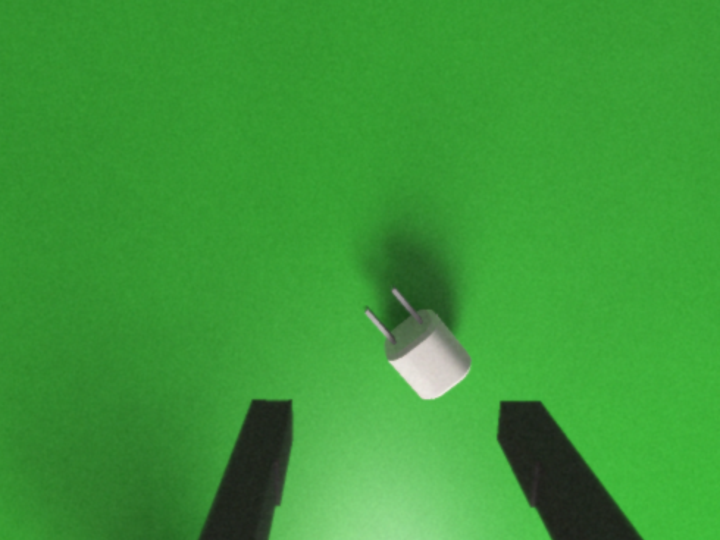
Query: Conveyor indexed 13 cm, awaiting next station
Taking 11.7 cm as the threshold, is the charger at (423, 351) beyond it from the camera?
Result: Yep
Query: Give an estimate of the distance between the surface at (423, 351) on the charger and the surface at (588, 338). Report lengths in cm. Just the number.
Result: 7.8
